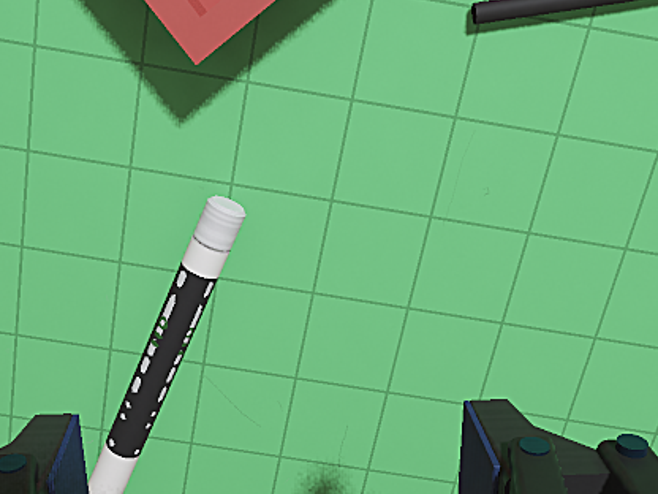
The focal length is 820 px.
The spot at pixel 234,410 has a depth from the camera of 23.6 centimetres.
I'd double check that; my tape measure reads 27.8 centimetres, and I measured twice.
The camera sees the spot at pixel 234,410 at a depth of 27.8 centimetres.
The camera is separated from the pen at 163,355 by 25.6 centimetres.
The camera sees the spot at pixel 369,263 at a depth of 26.3 centimetres.
